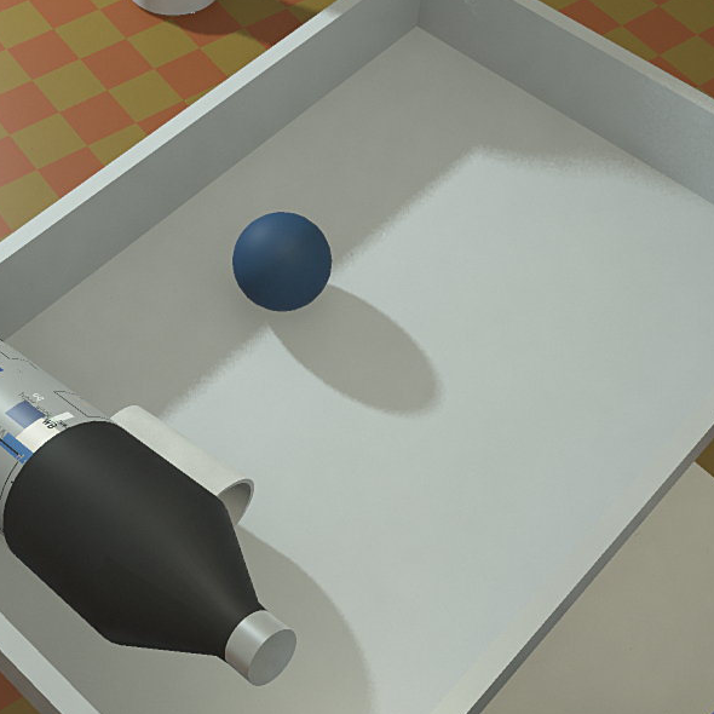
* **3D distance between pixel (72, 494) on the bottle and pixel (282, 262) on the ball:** 24.8cm
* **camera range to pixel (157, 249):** 82cm
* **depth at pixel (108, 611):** 53.7cm
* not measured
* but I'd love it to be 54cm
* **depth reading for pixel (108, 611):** 53.7cm
